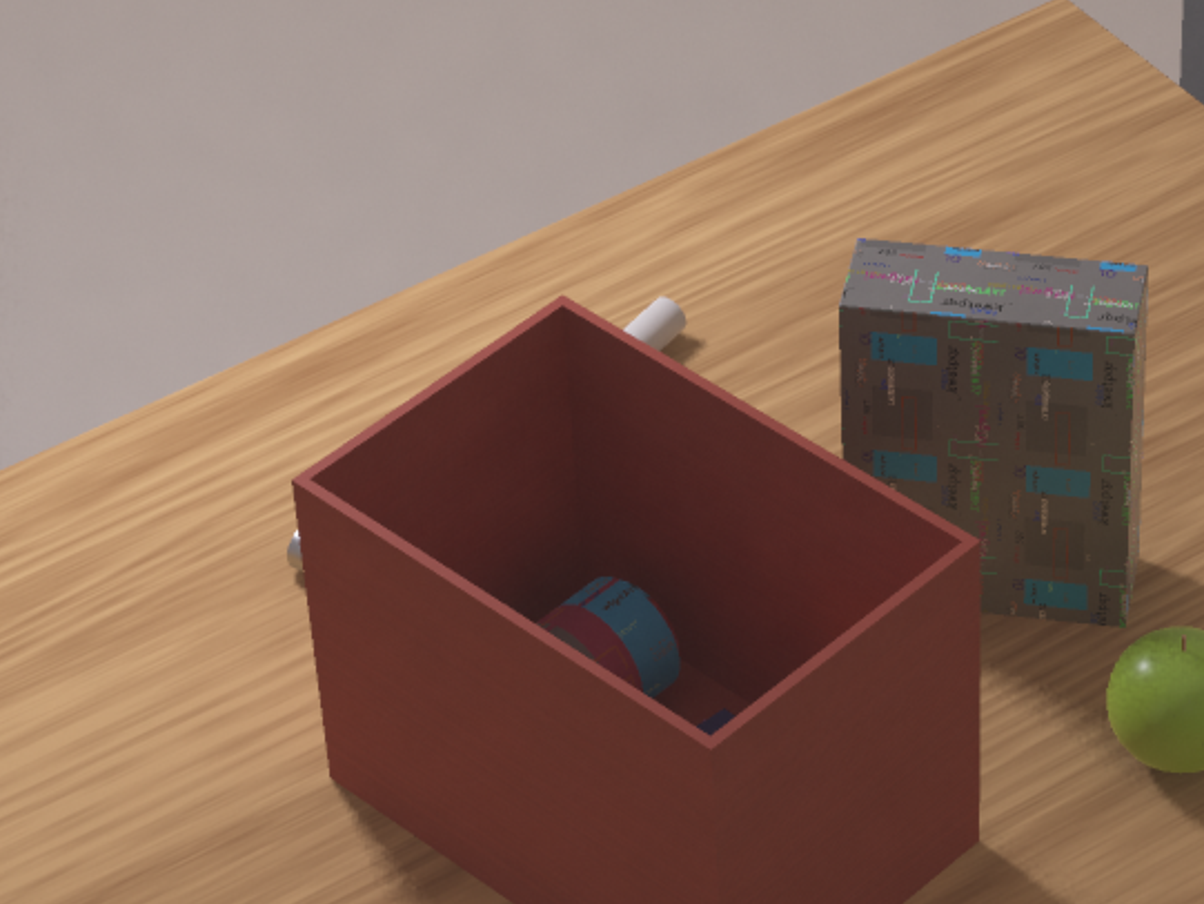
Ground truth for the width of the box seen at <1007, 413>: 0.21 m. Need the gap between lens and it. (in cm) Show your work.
Real size = 21.0 cm (from the question)
Edge pixels: (841, 426), (1141, 439)
Apparent size = √((1141 − 841)² + (439 − 426)²) = 300 px
Focal length ≈ 4730 px
Depth = focal length × real size ÷ apparent size = 4730 × 21.0 ÷ 300 = 331.1 cm
